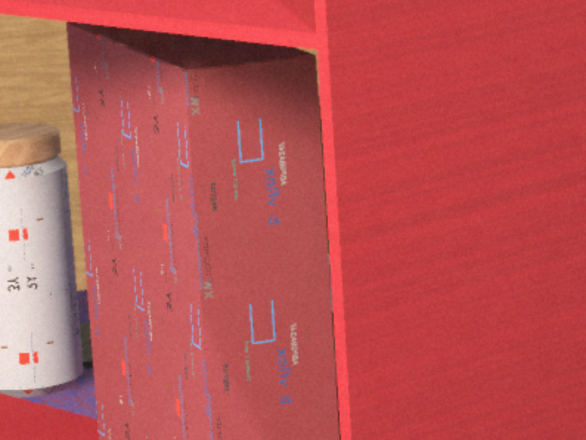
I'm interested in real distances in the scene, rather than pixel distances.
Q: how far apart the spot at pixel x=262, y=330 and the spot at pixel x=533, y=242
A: 14.8 centimeters.
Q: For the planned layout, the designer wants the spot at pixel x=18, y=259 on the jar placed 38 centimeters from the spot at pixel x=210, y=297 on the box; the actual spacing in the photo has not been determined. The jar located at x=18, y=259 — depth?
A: 163.2 centimeters.
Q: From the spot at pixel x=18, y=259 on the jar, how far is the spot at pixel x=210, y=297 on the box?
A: 37 centimeters.
